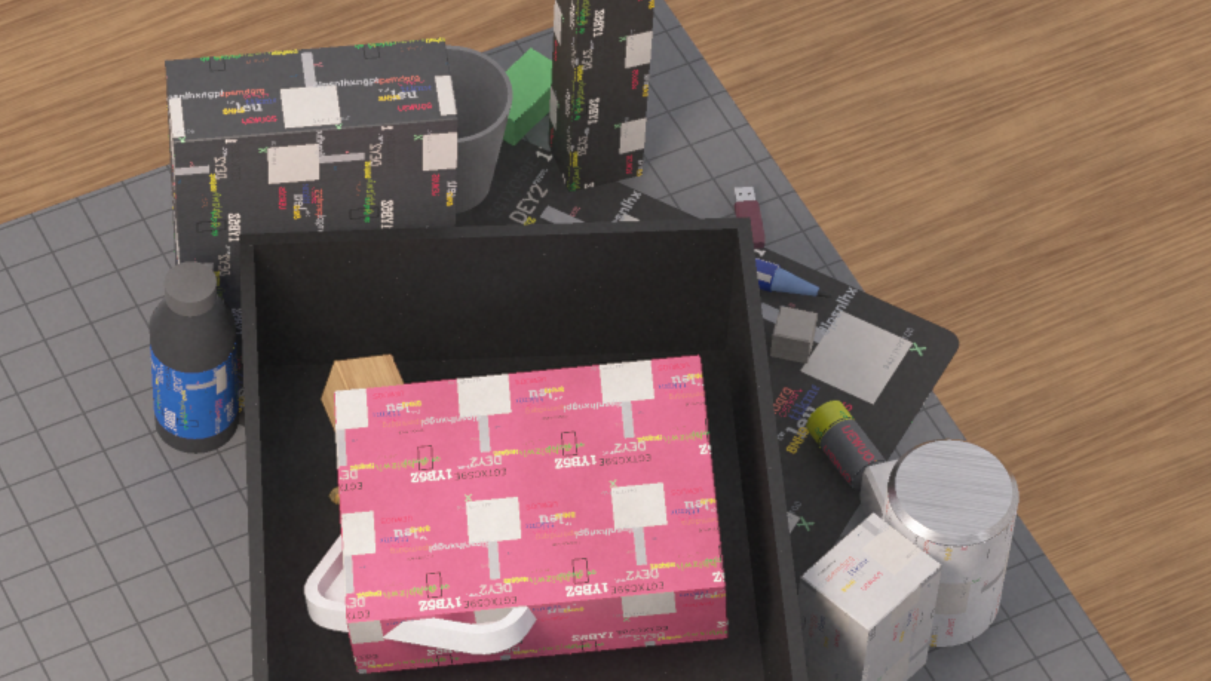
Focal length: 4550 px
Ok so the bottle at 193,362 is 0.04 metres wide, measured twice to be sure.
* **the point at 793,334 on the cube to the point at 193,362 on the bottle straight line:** 0.3 metres.
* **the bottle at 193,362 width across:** 0.04 metres.
